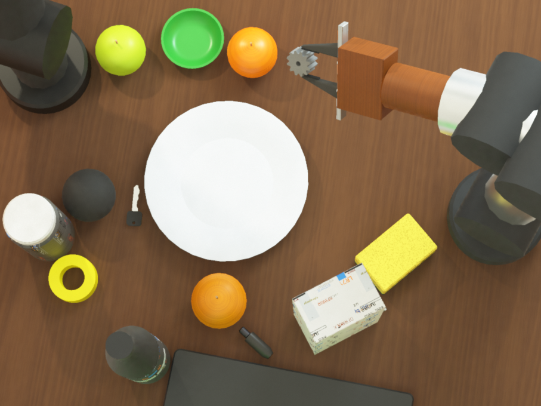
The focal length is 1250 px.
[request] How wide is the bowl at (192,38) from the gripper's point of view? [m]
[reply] 0.08 meters
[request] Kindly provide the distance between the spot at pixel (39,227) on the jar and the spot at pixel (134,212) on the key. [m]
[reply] 0.16 meters
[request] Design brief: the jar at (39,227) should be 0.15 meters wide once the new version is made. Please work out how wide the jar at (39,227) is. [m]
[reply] 0.06 meters
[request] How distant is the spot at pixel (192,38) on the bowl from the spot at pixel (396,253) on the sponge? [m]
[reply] 0.39 meters
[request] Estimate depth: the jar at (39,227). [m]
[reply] 1.48 meters
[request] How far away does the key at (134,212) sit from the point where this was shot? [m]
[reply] 1.61 meters
